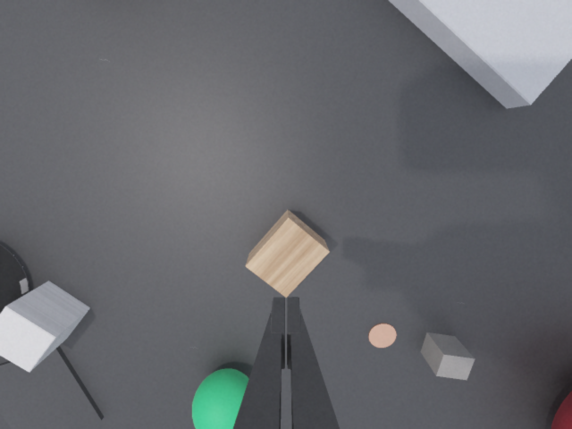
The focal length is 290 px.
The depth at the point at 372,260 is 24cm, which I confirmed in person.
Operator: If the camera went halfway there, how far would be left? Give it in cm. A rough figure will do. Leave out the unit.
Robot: 12
